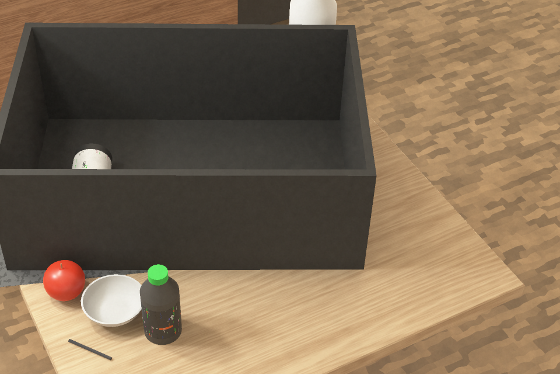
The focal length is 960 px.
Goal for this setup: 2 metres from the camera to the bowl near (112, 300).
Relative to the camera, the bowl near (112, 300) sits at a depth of 1.57 metres.
